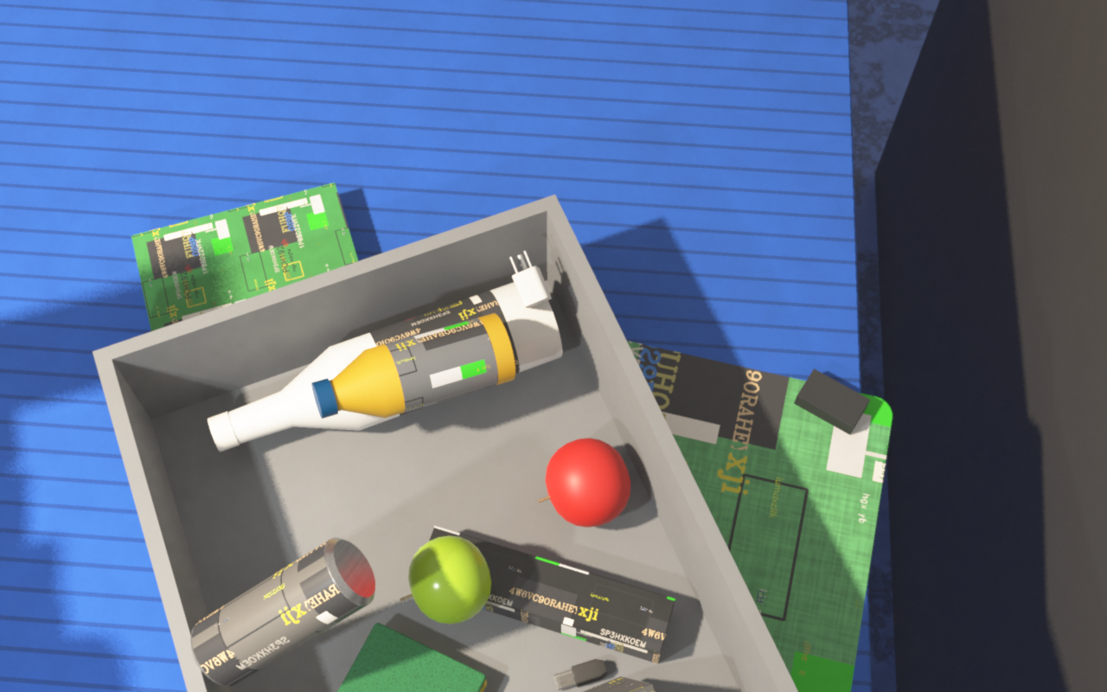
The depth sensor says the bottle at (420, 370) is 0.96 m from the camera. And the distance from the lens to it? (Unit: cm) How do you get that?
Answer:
Distance ~ 96.0 cm (given)
No estimate is needed, so the answer is 96.0 cm.
